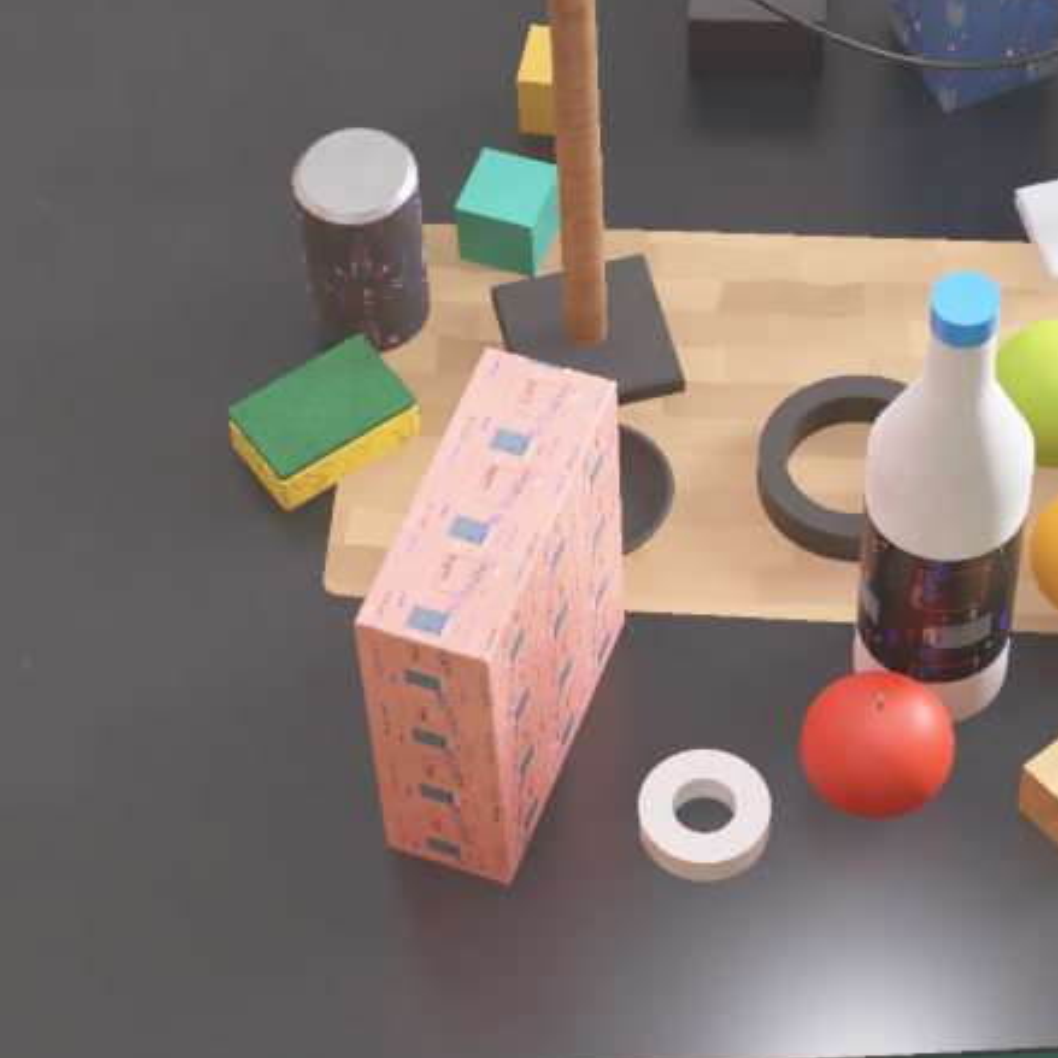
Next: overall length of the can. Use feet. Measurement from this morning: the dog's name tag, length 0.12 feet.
around 0.4 feet

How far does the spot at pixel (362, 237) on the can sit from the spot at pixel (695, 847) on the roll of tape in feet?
I get 1.2 feet.

